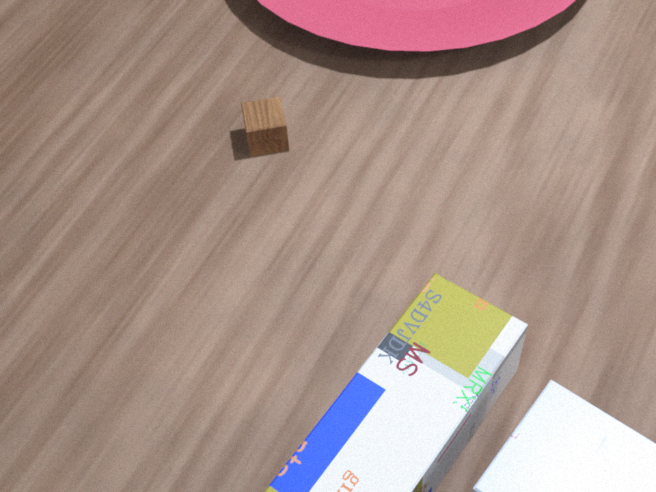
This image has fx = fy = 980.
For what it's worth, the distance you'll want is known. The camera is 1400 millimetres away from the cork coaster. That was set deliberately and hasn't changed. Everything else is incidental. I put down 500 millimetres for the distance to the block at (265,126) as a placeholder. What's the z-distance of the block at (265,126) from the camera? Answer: Roughly 481 millimetres.
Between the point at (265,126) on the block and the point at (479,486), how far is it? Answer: About 219 millimetres, straight-line.
